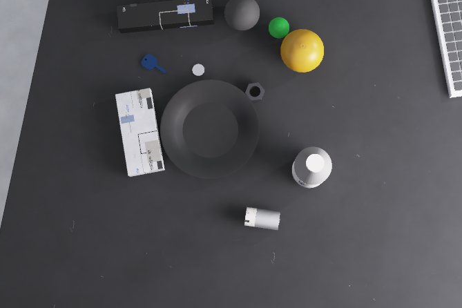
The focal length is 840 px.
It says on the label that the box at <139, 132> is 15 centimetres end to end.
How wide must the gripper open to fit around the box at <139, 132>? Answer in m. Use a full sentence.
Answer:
Measured across, the box at <139, 132> comes to 0.06 metres.
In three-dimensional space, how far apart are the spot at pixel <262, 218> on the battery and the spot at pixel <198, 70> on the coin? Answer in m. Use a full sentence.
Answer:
Measured in 3D, the distance from the spot at pixel <262, 218> on the battery to the spot at pixel <198, 70> on the coin is 0.3 metres.
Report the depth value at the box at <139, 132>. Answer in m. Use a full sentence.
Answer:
In camera coordinates, the box at <139, 132> has a depth of 1.52 metres.
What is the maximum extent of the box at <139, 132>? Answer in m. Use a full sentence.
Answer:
The true length of the box at <139, 132>, not its pixel size, is 0.15 metres.
